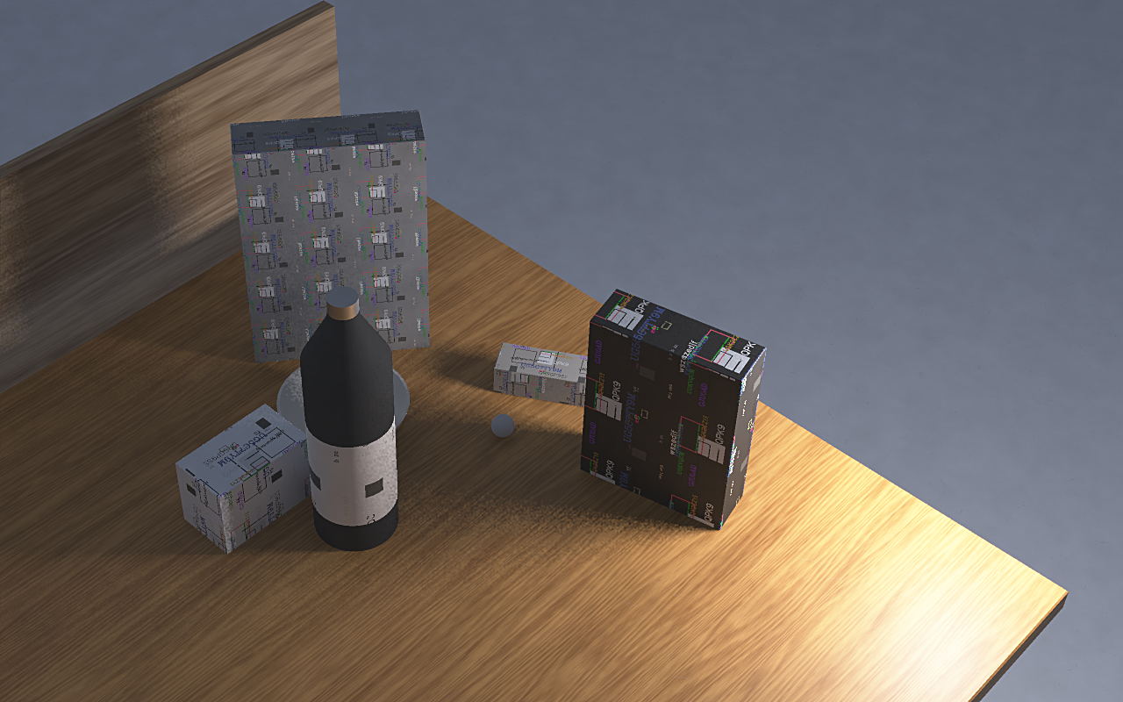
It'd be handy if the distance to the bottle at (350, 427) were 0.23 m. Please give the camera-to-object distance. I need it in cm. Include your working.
Physical size ~ 8.5 cm
Opposite edges: (305, 421), (393, 416)
Size in the image = sqrt((393 - 305)**2 + (421 - 416)**2) = 88 px
Focal length ~ 1760 px
Distance from the camera = focal length * physical size / size in the image = 1760 * 8.5 / 88 = 170.0 cm
